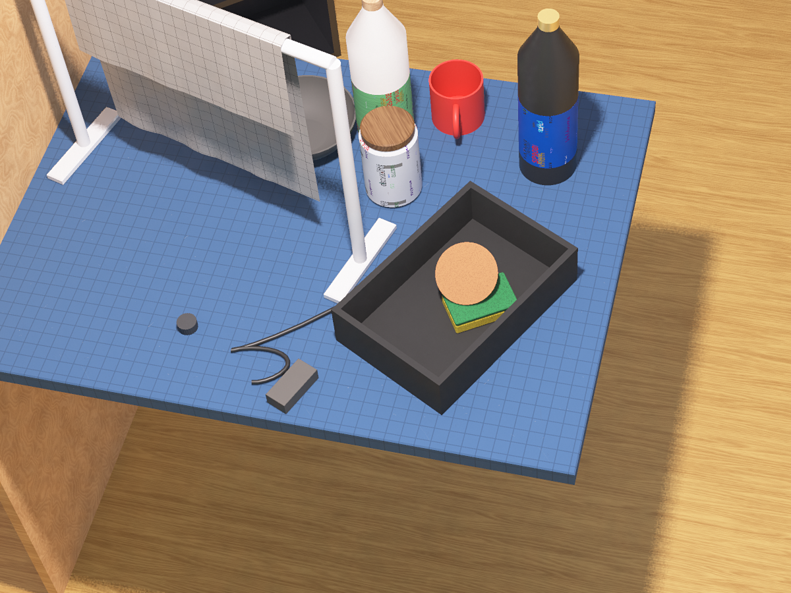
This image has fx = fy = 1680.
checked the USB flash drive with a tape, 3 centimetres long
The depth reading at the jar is 244 centimetres.
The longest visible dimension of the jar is 16 centimetres.
